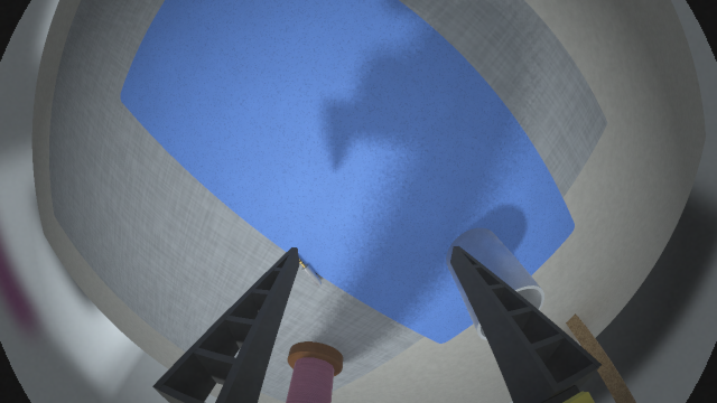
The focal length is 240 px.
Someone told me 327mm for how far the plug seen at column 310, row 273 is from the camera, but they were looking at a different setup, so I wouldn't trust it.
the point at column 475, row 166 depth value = 214mm.
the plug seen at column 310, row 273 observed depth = 254mm.
